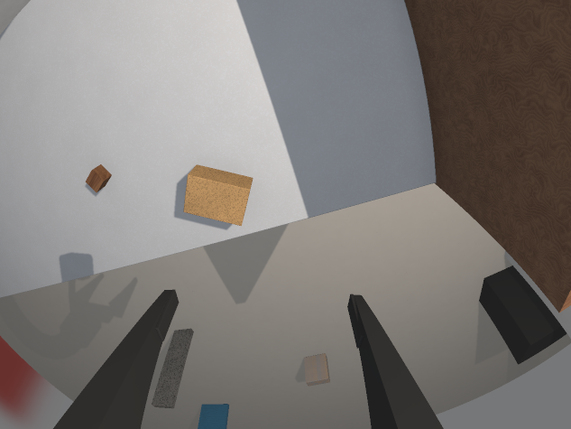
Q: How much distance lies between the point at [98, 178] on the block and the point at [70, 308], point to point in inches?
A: 84.9
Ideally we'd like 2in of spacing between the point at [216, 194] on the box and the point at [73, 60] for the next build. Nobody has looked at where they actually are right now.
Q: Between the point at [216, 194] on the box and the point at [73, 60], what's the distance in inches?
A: 12.5
